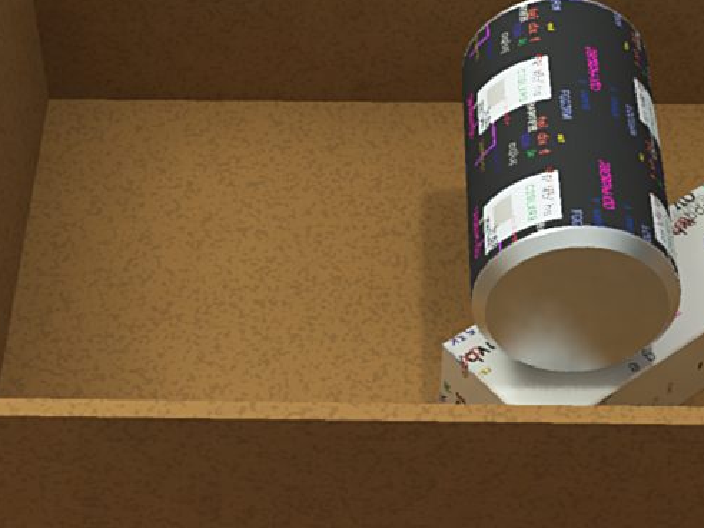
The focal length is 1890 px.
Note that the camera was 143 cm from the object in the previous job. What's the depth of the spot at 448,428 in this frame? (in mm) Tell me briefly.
512 millimetres from the camera.

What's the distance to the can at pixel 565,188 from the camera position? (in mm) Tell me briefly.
About 591 millimetres.

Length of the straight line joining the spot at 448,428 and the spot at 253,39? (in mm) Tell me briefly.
Roughly 275 millimetres.

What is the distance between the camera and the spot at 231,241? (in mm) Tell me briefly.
715 millimetres, roughly.

